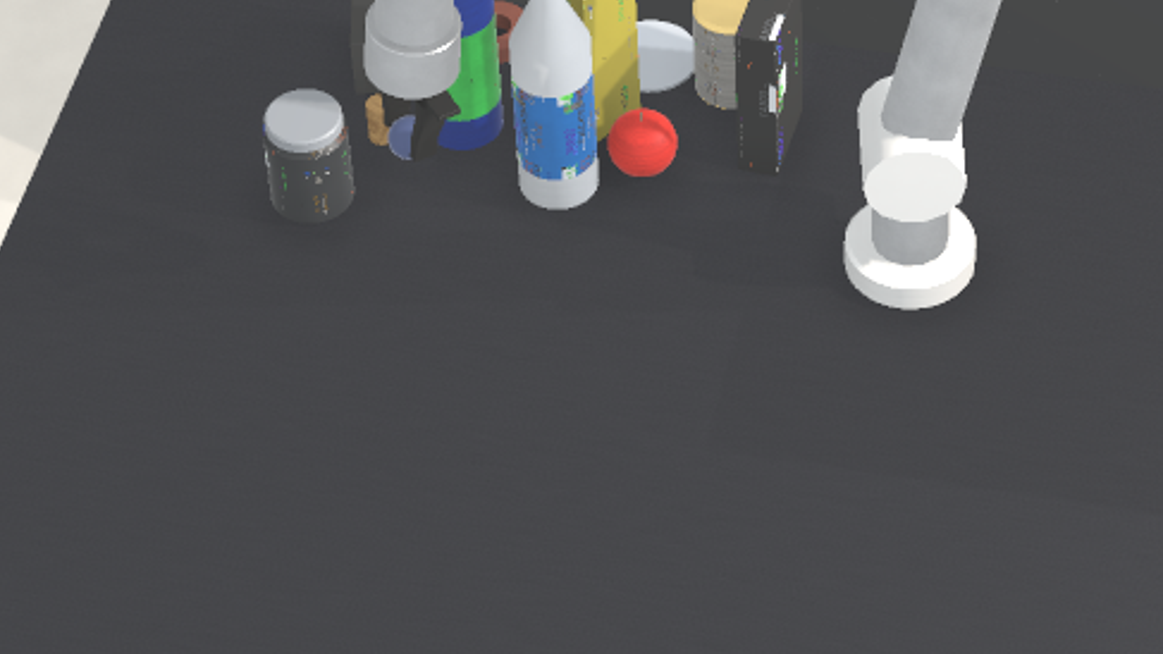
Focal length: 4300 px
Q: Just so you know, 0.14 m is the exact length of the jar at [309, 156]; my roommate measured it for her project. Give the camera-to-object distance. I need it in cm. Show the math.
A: Actual size = 14.0 cm (from the question)
Endpoints: (300, 92), (316, 220)
Apparent size = √((316 − 300)² + (220 − 92)²) = 129 px
Depth = focal length × actual size / apparent size = 4300 × 14.0 / 129 = 466.7 cm
